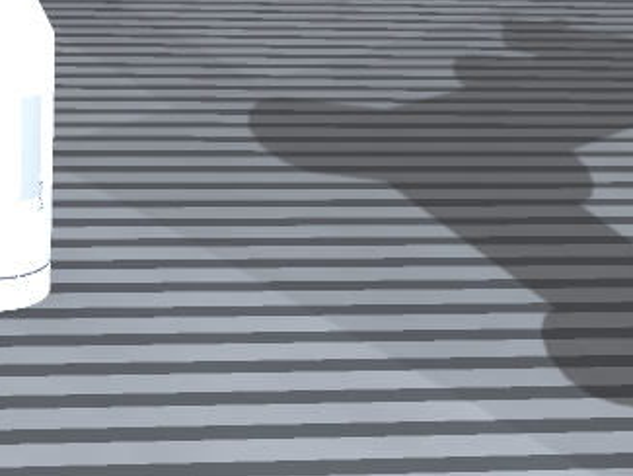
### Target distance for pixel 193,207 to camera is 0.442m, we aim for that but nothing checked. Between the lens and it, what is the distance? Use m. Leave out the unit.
0.954

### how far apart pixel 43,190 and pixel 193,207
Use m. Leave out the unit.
0.176

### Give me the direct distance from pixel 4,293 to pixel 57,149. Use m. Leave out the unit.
0.271

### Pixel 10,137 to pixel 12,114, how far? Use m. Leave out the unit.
0.011

